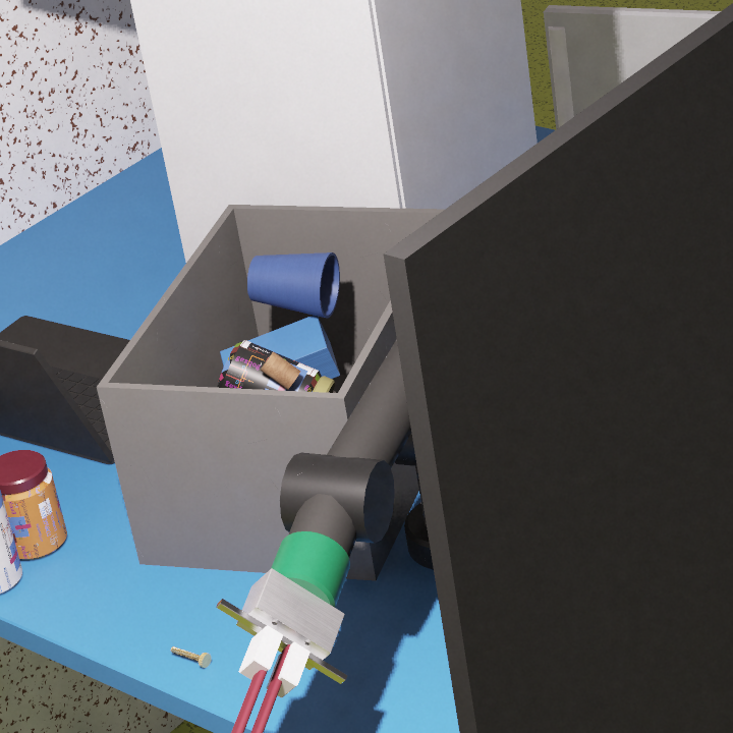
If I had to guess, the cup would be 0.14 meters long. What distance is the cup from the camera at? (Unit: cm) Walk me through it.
Actual size ≈ 10.2 cm
Edge pixels: (247, 285), (338, 285)
Size in pixels = 338 - 247 = 91 px
Focal length ≈ 2260 px
Depth = focal length · actual size / size in pixels = 2260 · 10.2 / 91 = 253.3 cm
